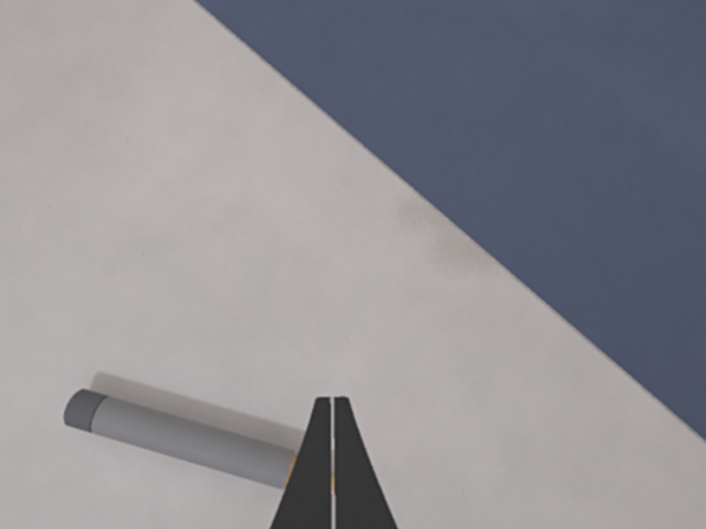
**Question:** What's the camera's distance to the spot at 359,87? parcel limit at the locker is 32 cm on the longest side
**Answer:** 95.6 cm

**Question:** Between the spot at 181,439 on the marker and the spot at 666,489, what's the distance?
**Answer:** 22.5 cm

